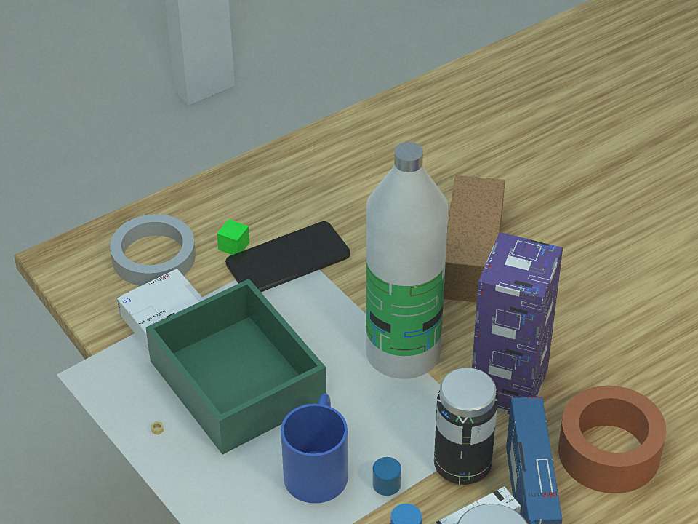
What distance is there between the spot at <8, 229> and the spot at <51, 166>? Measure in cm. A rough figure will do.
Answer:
18 centimeters
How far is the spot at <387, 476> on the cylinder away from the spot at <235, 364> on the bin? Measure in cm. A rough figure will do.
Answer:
25 centimeters
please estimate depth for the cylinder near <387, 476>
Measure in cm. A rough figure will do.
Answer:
174 centimeters
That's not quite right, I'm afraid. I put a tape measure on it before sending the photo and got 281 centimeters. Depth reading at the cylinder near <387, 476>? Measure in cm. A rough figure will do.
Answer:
281 centimeters
